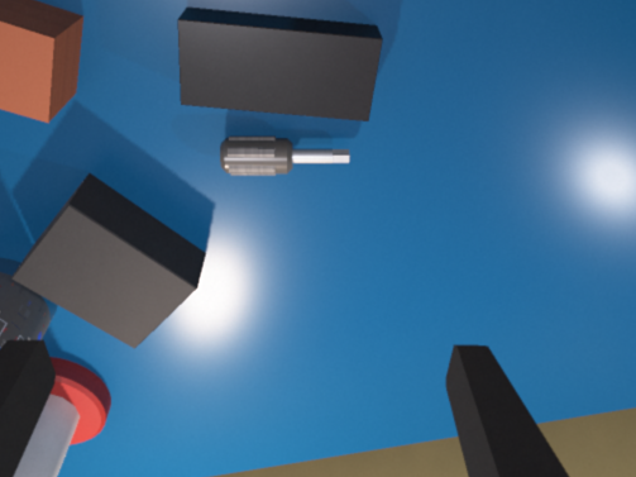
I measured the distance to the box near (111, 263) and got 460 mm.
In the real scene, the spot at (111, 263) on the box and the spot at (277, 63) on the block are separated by 213 mm, point to point.
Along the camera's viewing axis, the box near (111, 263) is 460 mm out.
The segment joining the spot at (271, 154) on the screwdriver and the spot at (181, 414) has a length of 369 mm.
